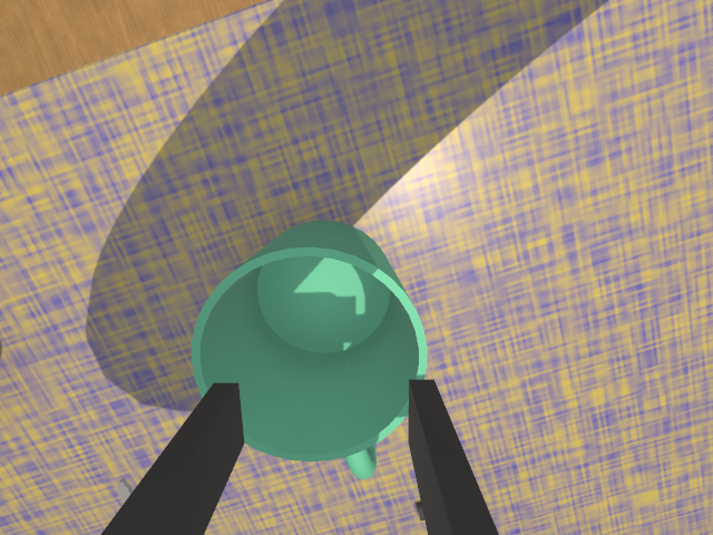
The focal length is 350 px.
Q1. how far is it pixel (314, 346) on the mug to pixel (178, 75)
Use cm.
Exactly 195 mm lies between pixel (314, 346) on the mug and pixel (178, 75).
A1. 19.5 centimeters.

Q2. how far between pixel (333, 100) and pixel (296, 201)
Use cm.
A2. About 6.7 centimeters.

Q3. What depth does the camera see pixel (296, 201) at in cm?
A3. About 23.4 centimeters.

